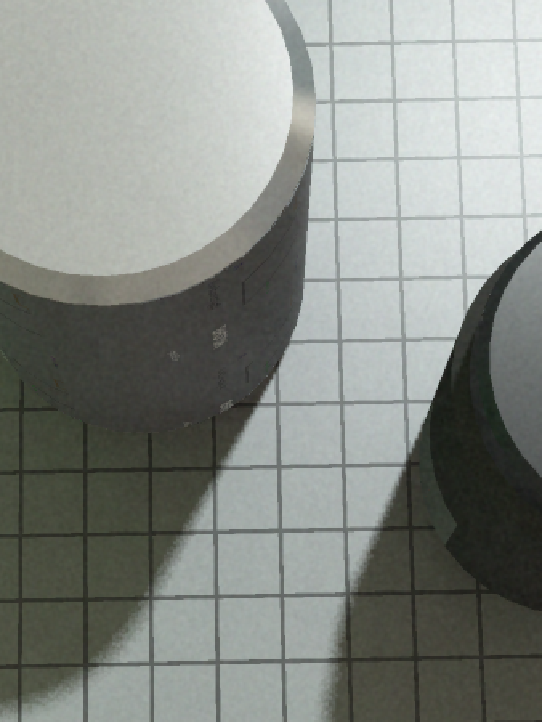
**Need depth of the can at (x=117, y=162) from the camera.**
30.9 cm.

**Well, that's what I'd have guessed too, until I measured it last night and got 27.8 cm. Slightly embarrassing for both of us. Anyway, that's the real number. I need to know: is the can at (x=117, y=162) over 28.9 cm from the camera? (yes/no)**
No.

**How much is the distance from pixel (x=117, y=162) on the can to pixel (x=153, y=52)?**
1.9 cm.

